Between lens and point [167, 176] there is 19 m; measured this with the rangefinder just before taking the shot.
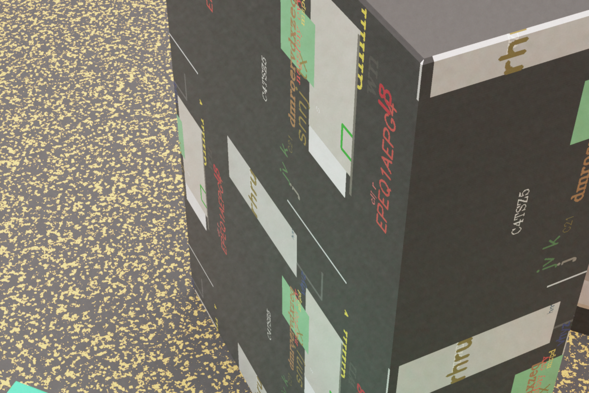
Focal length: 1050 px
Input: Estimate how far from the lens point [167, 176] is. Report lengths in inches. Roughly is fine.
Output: About 19 inches, going by the photo. Is 19 m a typo?
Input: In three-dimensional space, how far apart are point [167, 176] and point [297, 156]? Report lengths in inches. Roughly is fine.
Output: 9 inches
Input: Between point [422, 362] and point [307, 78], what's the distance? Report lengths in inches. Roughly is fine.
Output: 3 inches
